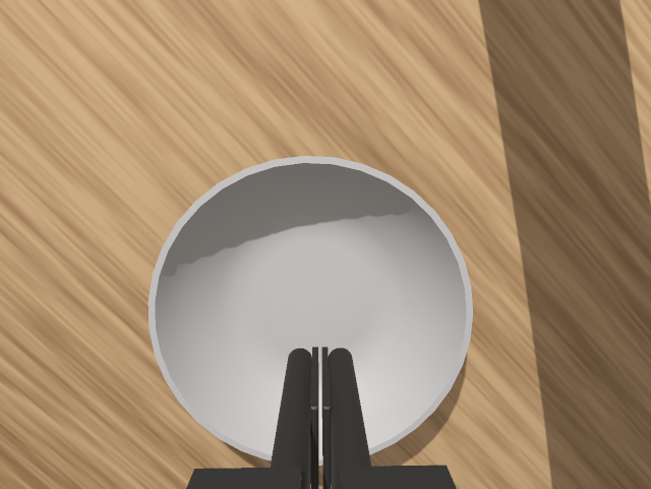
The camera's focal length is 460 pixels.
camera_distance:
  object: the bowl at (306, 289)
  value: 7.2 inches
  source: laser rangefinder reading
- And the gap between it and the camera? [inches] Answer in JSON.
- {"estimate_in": 7.2}
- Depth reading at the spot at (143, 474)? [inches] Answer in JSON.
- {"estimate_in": 7.9}
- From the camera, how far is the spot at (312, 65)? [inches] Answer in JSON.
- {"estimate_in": 6.7}
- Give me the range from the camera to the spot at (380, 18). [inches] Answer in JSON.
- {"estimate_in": 6.6}
